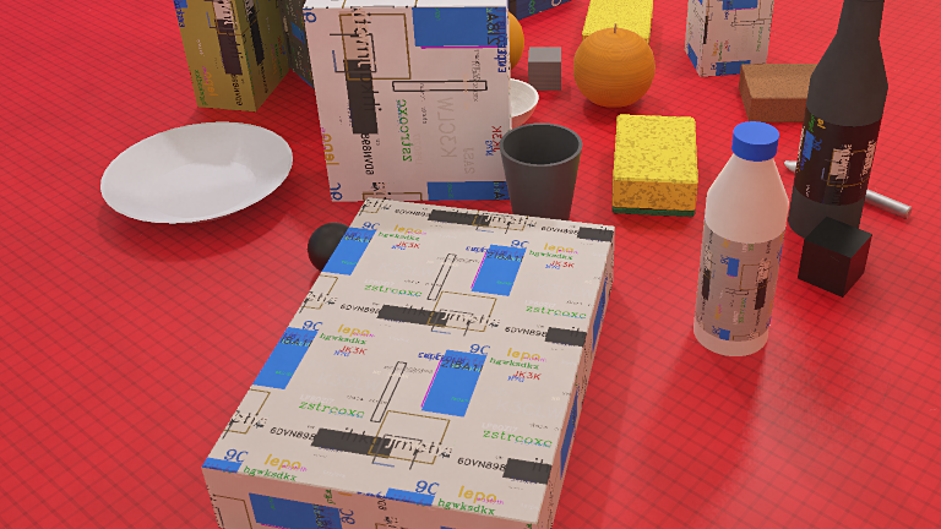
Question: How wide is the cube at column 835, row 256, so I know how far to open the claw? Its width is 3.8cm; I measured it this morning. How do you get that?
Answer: Real size = 3.8 cm (given)
So the width is 3.8 cm.
